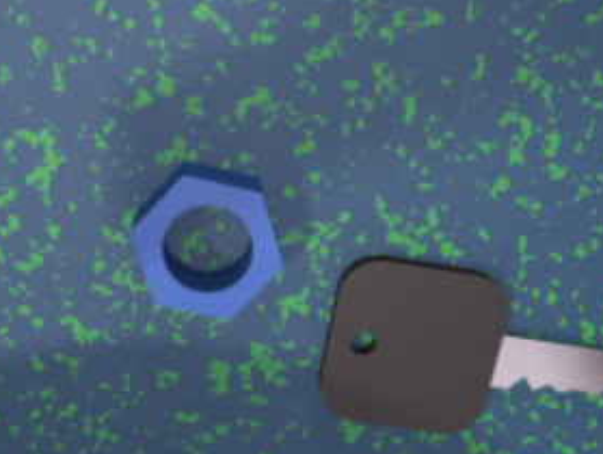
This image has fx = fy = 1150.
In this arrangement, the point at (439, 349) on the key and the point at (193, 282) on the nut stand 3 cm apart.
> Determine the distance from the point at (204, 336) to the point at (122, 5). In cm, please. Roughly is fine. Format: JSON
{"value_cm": 4}
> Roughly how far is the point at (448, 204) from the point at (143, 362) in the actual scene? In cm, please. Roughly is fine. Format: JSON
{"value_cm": 4}
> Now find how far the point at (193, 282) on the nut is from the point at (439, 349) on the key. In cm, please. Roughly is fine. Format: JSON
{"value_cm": 3}
